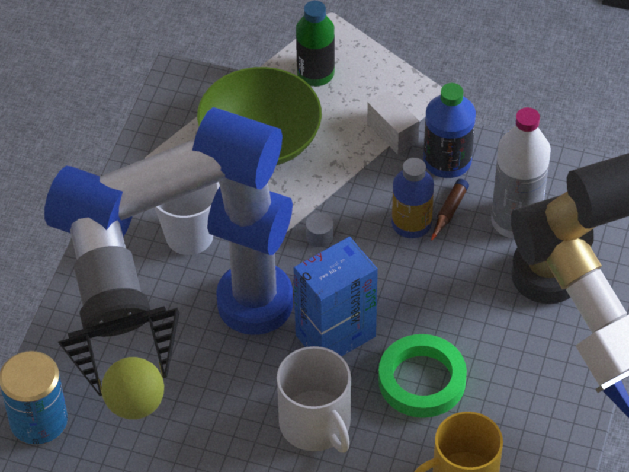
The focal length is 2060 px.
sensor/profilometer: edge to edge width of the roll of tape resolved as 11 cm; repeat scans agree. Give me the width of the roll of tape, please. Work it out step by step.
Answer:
Physical span = 11.0 cm (given)
No estimate is needed, so the answer is 11.0 cm.
